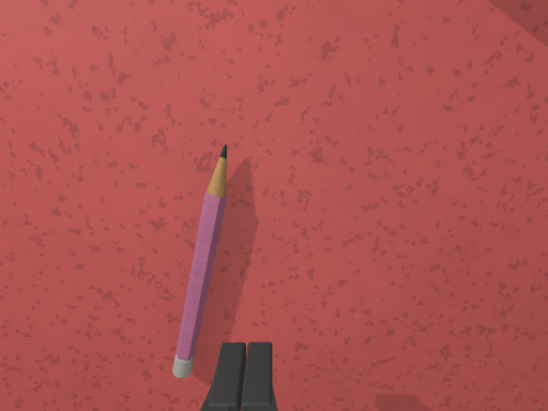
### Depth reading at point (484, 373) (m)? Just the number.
0.154

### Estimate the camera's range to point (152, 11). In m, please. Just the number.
0.109

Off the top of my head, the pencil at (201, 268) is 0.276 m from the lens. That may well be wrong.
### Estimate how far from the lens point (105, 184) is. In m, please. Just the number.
0.129

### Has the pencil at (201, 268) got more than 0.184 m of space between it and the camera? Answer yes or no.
No.

